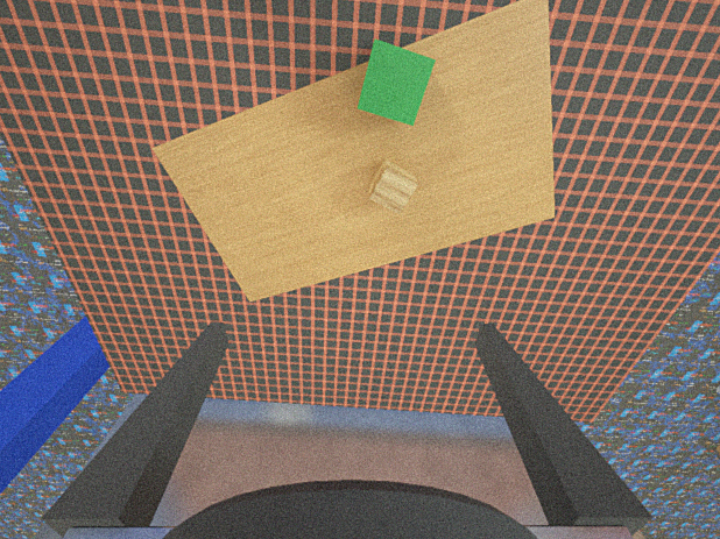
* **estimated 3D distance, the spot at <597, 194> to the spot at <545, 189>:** 0.07 m.
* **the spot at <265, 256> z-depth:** 0.47 m.
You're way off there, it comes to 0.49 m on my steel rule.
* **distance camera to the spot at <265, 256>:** 0.49 m.
